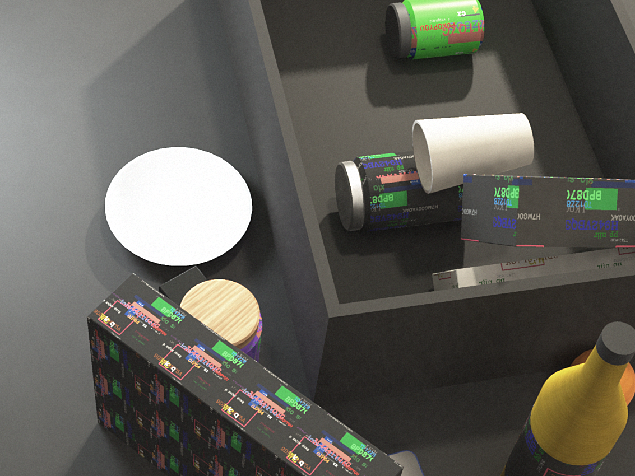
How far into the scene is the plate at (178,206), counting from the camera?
Estimated at 1.444 m.
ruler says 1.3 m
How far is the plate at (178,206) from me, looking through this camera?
The depth is 1.3 m.
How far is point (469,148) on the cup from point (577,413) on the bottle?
0.302 m
